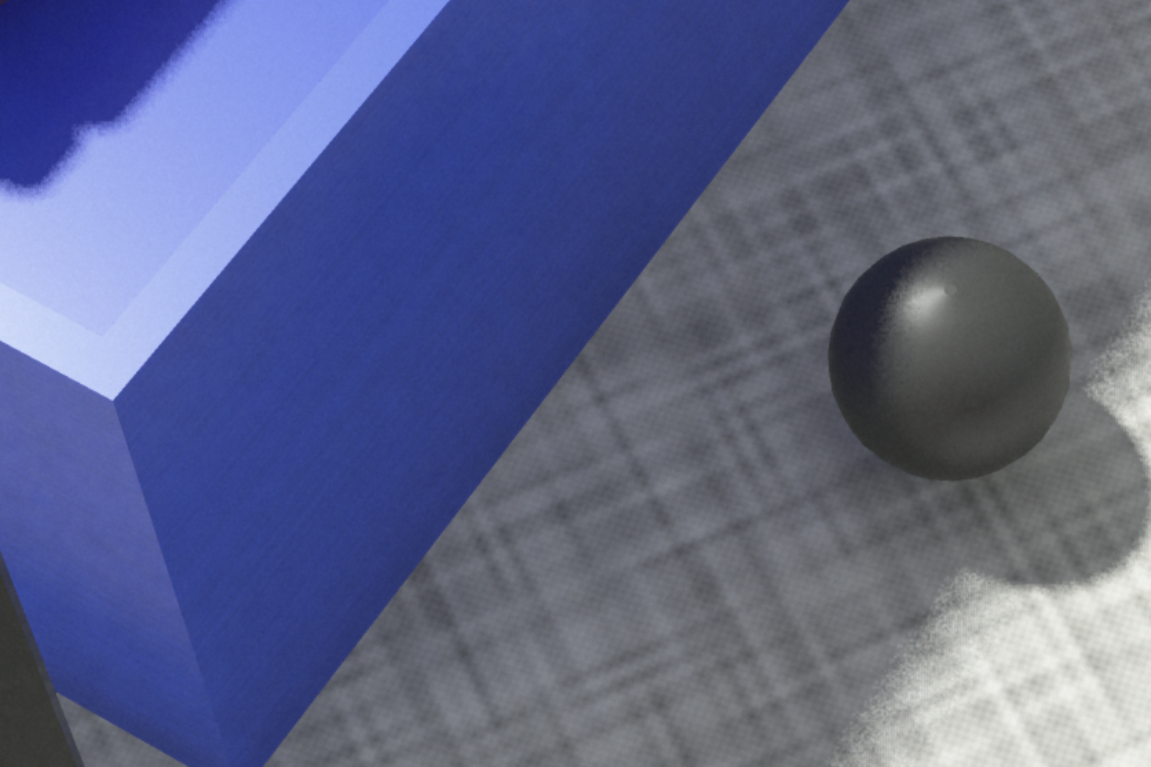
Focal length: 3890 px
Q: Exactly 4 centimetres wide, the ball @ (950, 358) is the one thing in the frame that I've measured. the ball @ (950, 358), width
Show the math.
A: True size ~ 4.0 cm (as stated)
So the width is 4.0 cm.
